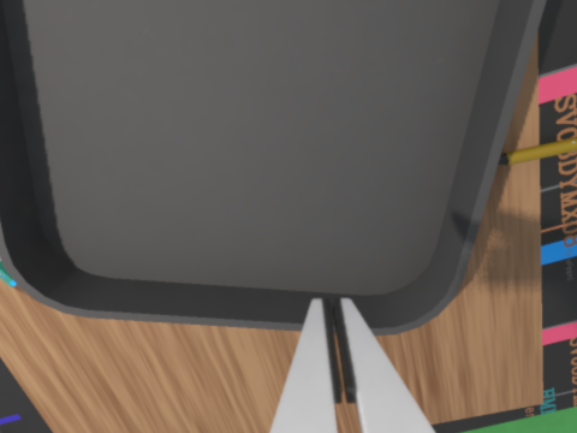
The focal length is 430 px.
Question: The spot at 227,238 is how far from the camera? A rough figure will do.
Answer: 10 in.

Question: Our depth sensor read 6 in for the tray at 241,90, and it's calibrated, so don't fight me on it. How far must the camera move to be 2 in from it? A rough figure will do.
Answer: That would be 4 in.

